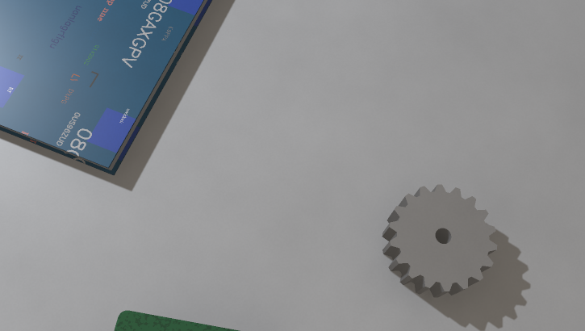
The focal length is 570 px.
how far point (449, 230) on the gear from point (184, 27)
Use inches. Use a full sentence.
The 3D distance between point (449, 230) on the gear and point (184, 27) comes to 6.4 in.
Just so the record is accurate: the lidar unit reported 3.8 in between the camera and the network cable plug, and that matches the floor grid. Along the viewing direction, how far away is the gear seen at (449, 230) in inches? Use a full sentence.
In camera coordinates, the gear seen at (449, 230) has a depth of 9.7 in.
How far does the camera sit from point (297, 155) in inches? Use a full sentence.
The scene depth at point (297, 155) is 10.9 in.
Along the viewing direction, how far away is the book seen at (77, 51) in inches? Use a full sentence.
The book seen at (77, 51) has a depth from the camera of 11.1 in.
